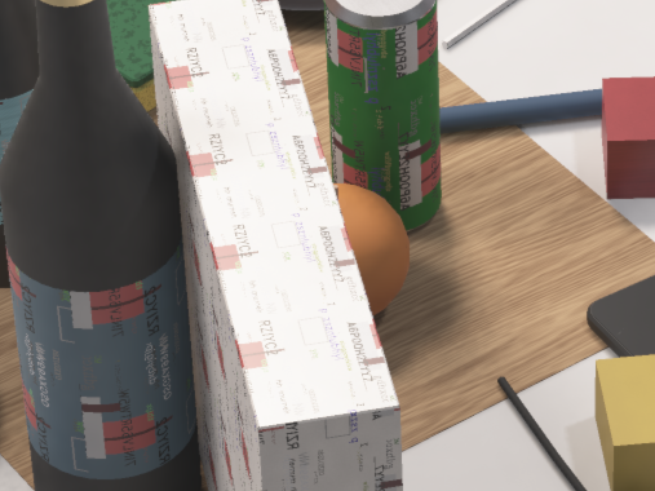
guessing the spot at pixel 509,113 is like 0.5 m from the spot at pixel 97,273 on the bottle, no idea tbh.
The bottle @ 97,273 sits 1.7 m from the camera.
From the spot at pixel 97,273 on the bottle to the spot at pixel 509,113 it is 0.4 m.
